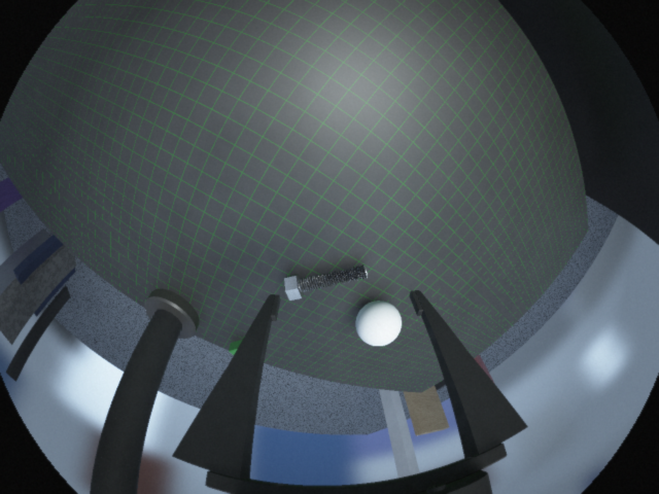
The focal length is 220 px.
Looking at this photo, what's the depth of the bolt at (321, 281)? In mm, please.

226 mm.

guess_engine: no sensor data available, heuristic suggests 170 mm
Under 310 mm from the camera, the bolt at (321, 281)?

Yes.

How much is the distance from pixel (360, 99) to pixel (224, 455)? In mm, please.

228 mm.

